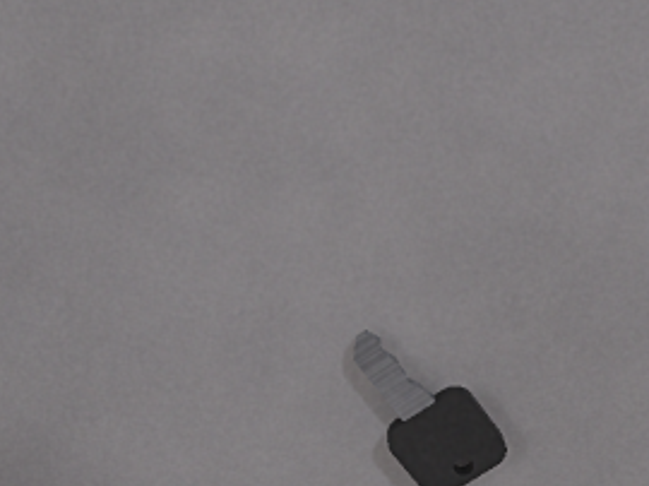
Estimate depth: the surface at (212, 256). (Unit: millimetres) Approximately 141 mm.
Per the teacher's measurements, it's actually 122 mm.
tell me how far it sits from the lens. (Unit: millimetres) 122 mm.
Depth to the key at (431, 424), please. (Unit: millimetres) Approximately 128 mm.
